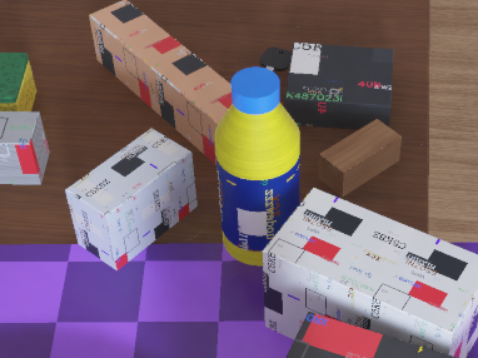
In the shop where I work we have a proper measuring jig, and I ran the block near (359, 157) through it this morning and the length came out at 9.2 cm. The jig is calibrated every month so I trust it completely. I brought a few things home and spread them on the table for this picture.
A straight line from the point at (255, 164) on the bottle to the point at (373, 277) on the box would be 14.2 cm long.
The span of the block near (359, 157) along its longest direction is 9.2 cm.
